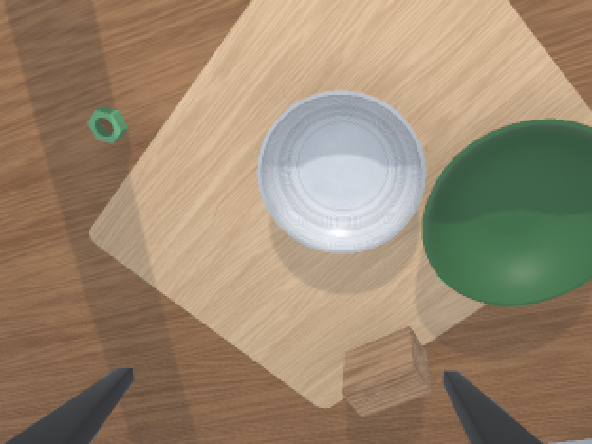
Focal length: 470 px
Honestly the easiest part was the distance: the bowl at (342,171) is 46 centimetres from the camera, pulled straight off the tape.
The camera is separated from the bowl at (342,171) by 46 centimetres.
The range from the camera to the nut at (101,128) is 48 centimetres.
